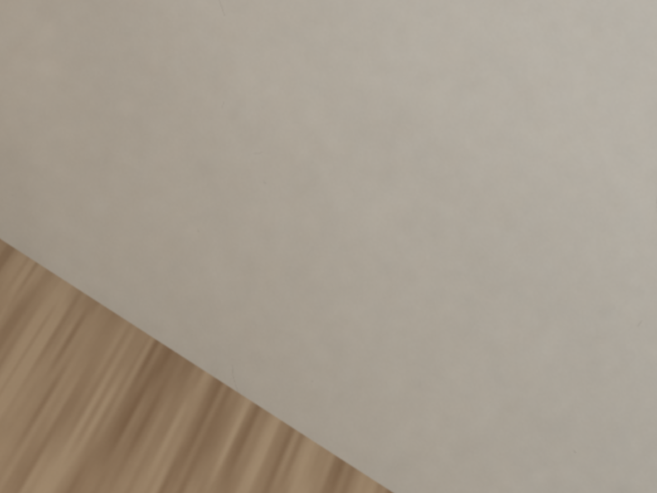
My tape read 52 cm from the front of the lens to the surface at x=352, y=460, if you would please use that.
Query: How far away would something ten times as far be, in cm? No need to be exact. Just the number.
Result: 520
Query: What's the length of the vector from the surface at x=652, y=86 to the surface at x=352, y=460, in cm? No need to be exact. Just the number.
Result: 19
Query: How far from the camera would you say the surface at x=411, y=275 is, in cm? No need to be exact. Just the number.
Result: 46
